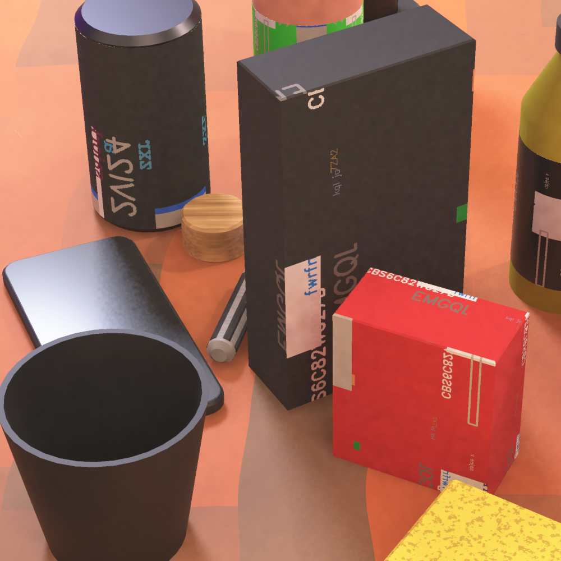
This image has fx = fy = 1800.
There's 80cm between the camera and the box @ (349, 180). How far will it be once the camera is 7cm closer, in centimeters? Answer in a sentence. That comes to 73cm.
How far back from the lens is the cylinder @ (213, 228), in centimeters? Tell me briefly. 94.5cm from the camera.
